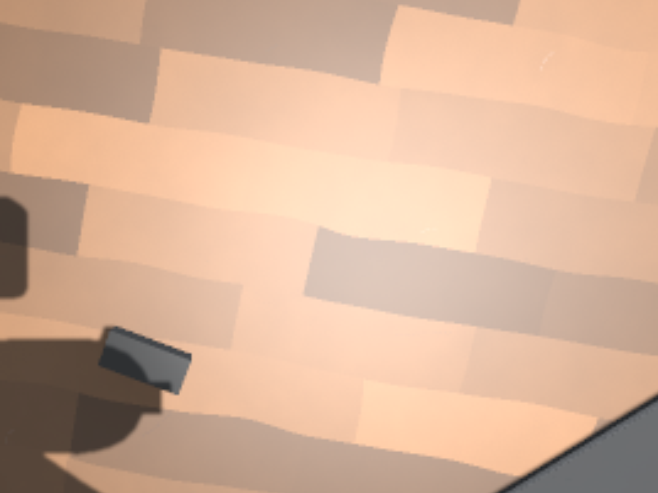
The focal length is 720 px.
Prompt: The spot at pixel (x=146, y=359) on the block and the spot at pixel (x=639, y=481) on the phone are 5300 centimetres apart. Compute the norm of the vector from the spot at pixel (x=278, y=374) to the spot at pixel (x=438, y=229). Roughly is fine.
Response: 11 centimetres

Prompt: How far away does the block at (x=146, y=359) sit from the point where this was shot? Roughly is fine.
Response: 34 centimetres

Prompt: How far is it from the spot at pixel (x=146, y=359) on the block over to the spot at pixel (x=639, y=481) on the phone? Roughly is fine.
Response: About 26 centimetres, going by the photo. Is 5300 centimetres a typo?

